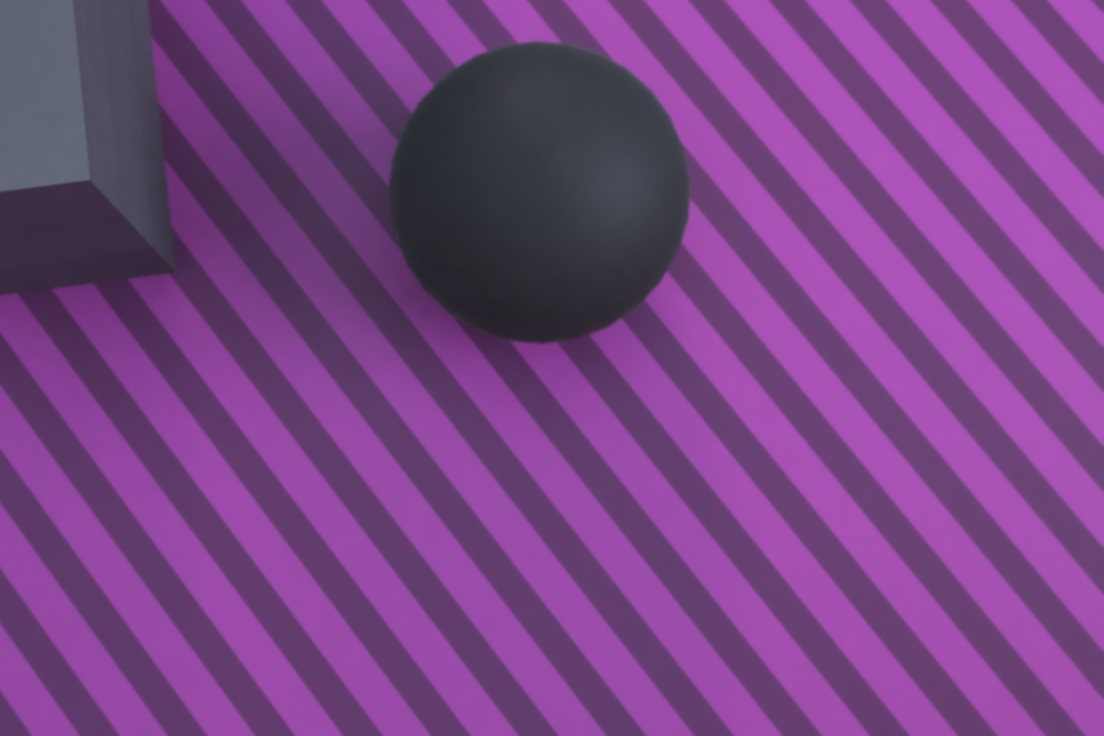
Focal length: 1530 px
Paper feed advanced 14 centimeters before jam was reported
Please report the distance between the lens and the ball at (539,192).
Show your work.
Actual size ≈ 4.1 cm
Edges: (433, 299), (645, 86)
Size in pixels = √((645 - 433)² + (299 - 86)²) = 301 px
Depth = focal length × actual size / size in pixels = 1530 × 4.1 / 301 = 20.8 cm
